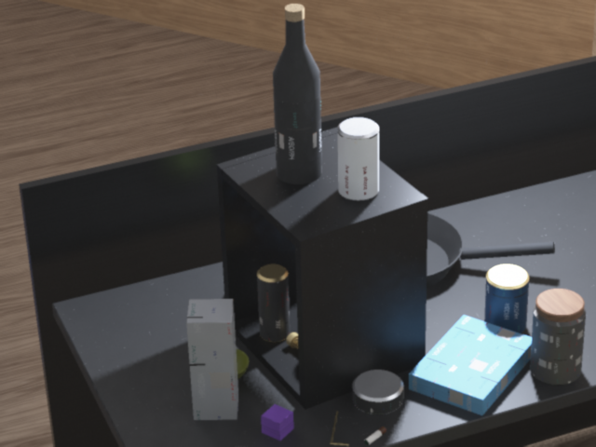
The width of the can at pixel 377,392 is 8 cm.
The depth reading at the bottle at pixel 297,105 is 278 cm.
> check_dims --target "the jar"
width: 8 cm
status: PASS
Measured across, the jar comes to 8 cm.
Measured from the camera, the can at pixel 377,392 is 268 cm away.
